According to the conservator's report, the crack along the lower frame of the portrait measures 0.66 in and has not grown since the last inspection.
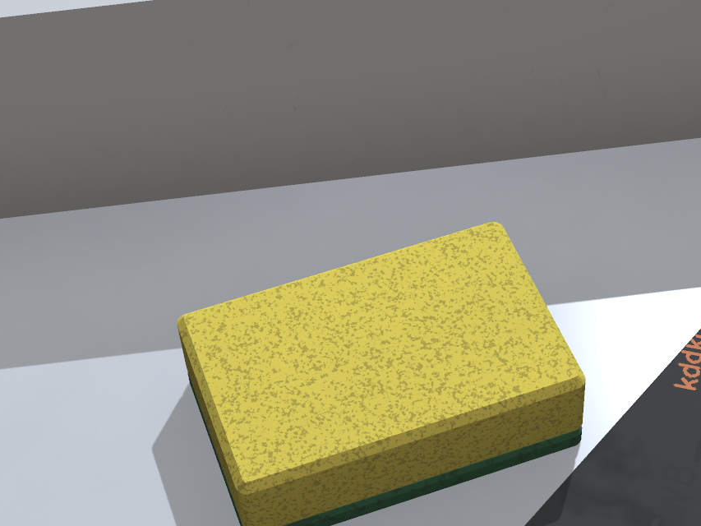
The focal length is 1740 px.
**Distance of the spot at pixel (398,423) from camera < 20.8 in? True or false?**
True

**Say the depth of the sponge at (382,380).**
16.6 in

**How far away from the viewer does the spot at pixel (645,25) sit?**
18.5 in

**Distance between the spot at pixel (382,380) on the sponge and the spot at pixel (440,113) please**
3.9 in

